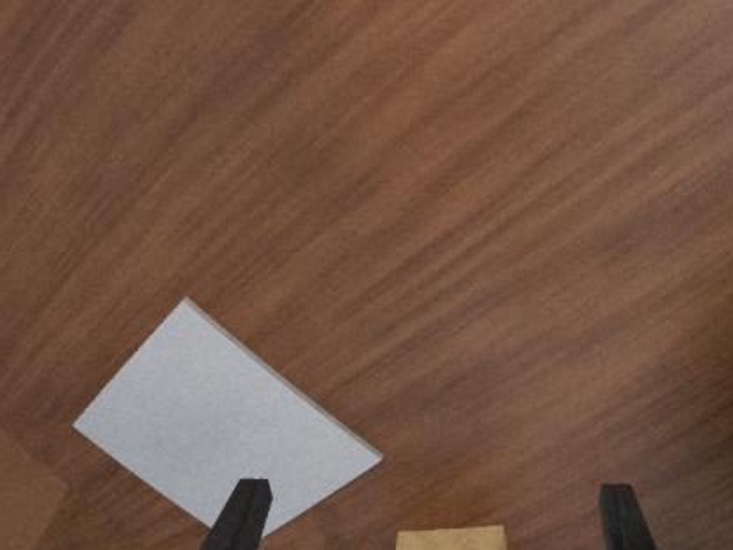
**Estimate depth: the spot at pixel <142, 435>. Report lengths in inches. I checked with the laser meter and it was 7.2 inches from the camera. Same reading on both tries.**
7.2 inches

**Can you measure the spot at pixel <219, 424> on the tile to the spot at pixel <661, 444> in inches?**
4.5 inches

